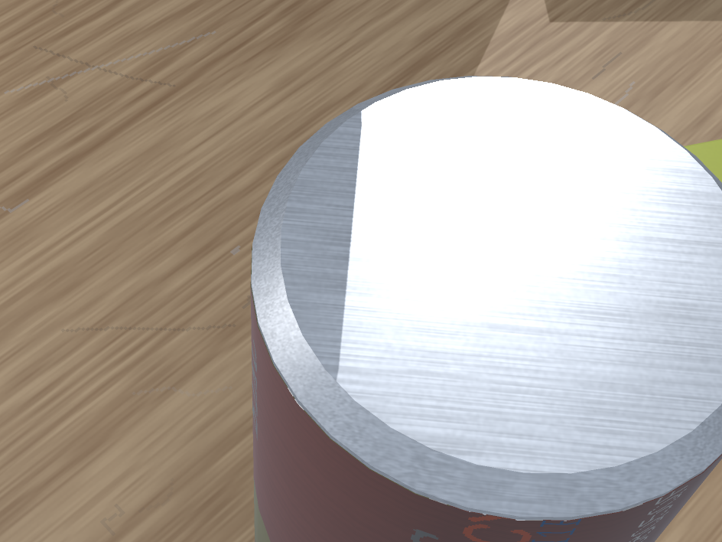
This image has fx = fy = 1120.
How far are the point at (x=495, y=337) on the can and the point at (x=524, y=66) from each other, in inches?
7.8 inches
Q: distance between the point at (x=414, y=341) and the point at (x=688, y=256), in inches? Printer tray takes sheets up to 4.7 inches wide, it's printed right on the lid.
1.6 inches
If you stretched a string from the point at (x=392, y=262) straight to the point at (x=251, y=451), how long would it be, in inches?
4.5 inches
